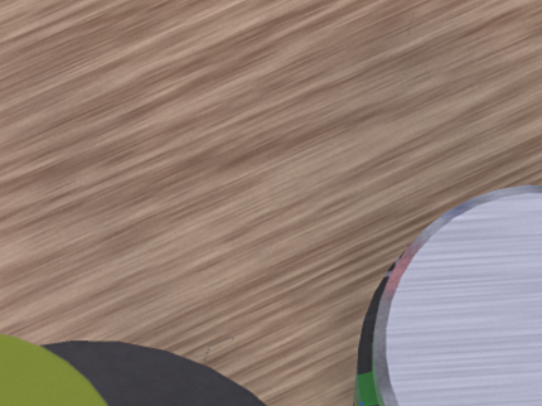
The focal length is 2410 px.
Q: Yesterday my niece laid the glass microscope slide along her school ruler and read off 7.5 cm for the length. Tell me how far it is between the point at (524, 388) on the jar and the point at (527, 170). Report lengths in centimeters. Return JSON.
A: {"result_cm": 14.1}
